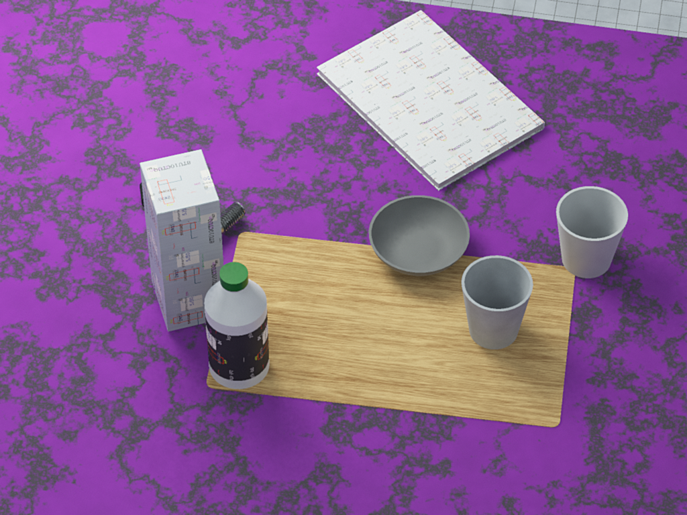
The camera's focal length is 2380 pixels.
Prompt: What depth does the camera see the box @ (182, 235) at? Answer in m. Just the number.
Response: 2.53

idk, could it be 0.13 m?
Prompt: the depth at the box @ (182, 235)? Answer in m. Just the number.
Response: 2.53

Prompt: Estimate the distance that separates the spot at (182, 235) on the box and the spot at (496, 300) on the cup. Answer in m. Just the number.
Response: 0.37

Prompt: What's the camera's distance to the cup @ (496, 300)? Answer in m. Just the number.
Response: 2.65

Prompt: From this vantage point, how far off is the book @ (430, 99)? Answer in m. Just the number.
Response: 2.86

